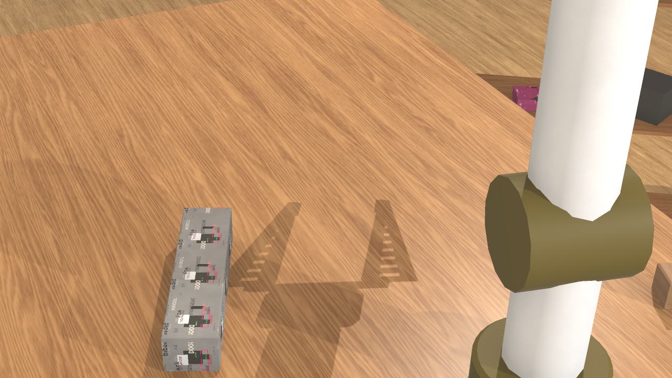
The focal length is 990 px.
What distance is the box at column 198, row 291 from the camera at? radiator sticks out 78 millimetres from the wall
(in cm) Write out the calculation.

Real size ≈ 4.9 cm
Edges: (170, 286), (227, 292)
Size in pixels = √((227 − 170)² + (292 − 286)²) = 57 px
Depth = focal length × real size / size in pixels = 990 × 4.9 / 57 = 85.1 cm
